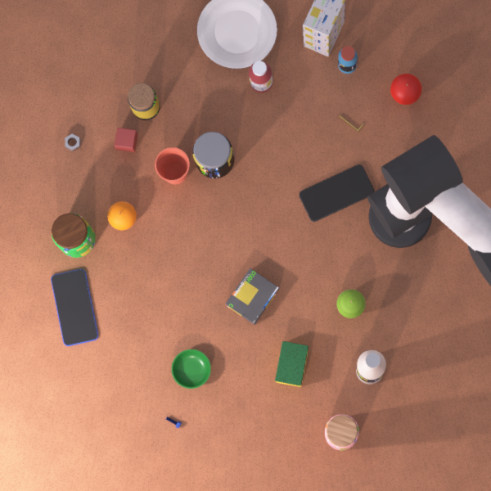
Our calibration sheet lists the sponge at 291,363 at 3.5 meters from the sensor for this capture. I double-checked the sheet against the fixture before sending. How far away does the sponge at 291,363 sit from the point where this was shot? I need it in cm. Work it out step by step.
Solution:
Distance from the camera = 350.0 cm (given)
So the depth is 350.0 cm.
